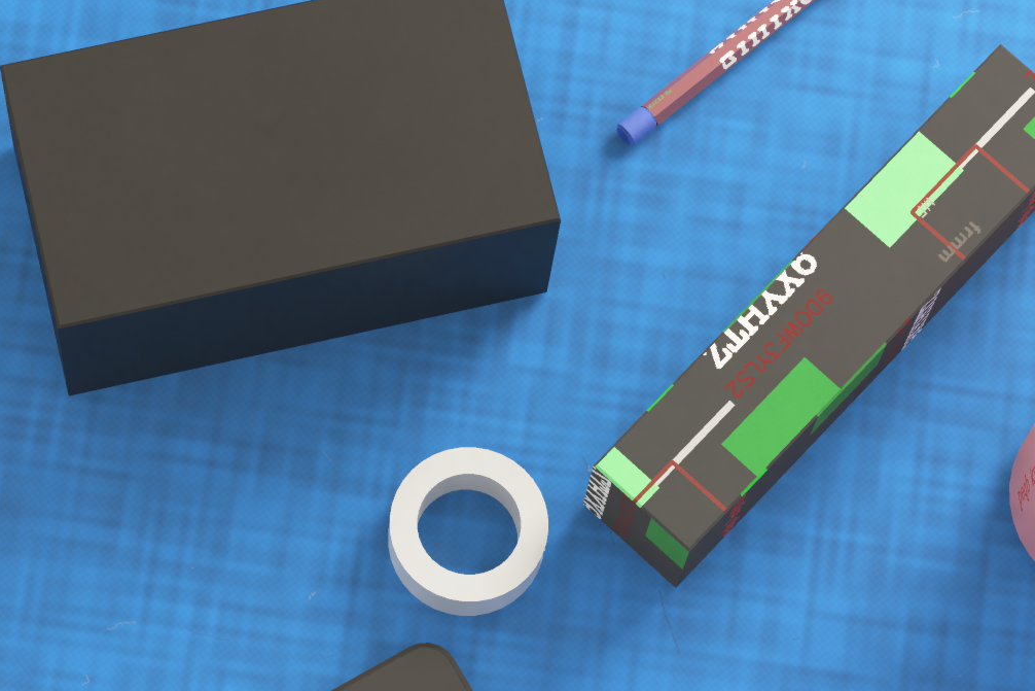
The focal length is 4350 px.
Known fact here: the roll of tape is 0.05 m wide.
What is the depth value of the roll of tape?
The roll of tape has a depth from the camera of 1.39 m.
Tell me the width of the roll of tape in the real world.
The span of the roll of tape from edge to edge is 0.05 m.
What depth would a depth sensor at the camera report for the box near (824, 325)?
Relative to the camera, the box near (824, 325) sits at a depth of 1.38 m.
